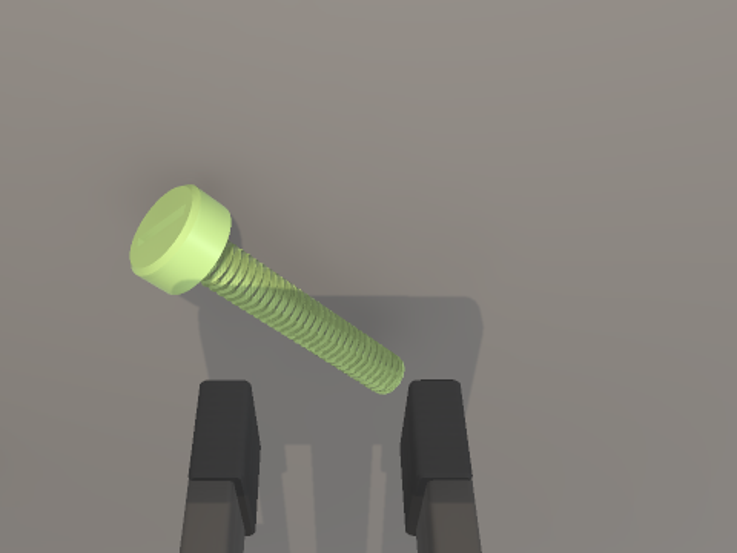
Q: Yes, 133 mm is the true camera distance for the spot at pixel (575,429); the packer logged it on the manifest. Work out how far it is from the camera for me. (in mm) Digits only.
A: 133
